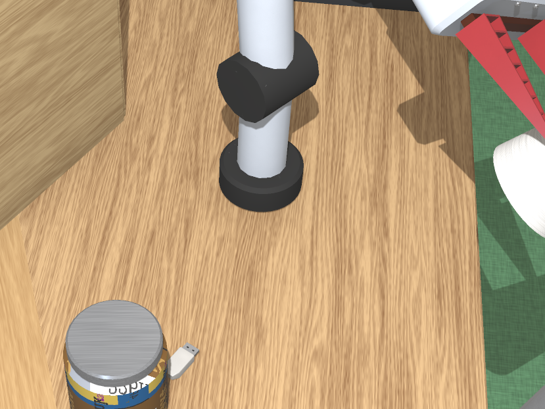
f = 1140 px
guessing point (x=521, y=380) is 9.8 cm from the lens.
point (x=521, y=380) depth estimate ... 194 cm.
